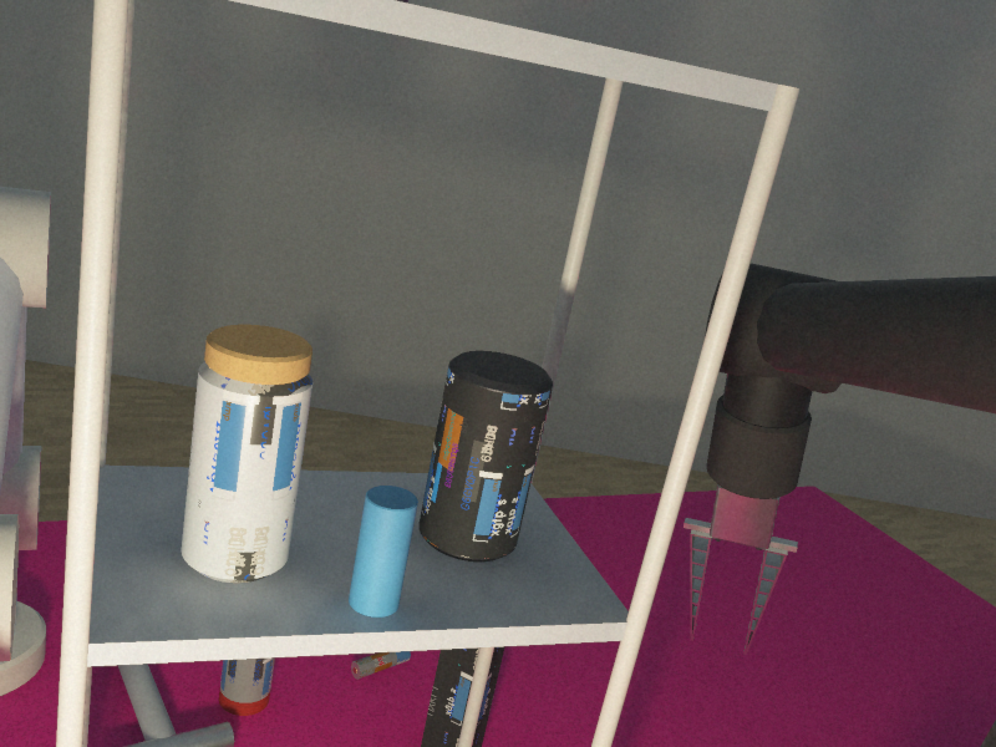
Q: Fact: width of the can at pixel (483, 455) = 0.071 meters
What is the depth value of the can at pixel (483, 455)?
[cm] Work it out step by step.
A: Actual size ≈ 7.1 cm, as given
Edge pixels: (433, 446), (533, 466)
Size in the image = √((533 − 433)² + (466 − 446)²) = 102 px
Focal length ≈ 940 px
Distance = focal length × actual size ÷ size in the image = 940 × 7.1 ÷ 102 = 65.4 cm
